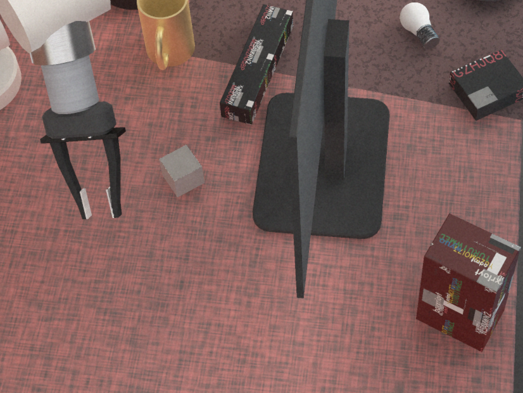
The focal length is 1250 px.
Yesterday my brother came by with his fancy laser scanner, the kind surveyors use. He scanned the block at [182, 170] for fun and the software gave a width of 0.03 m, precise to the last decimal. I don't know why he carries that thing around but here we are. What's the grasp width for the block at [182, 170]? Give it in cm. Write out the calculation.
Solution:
Actual span = 3.0 cm (as stated)
Answer: 3.0 cm
